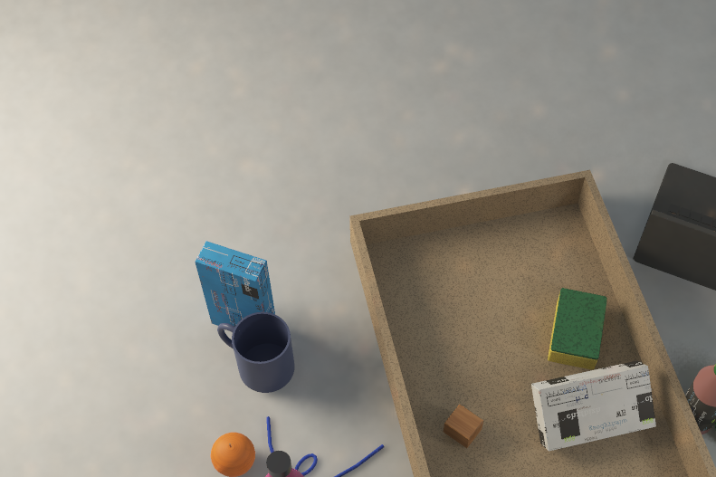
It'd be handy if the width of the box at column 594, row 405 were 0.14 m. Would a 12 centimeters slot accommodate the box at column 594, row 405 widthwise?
yes
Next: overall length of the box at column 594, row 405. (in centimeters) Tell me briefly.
It's about 17 centimeters long.
